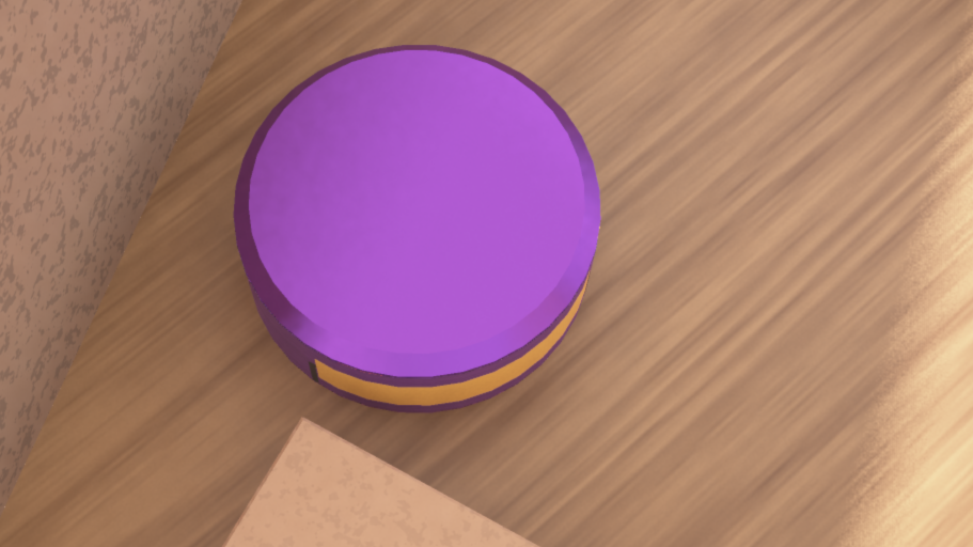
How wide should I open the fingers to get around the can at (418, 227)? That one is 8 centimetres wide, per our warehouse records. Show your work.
Actual span ≈ 8.0 cm (from the question)
So the width is 8.0 cm.
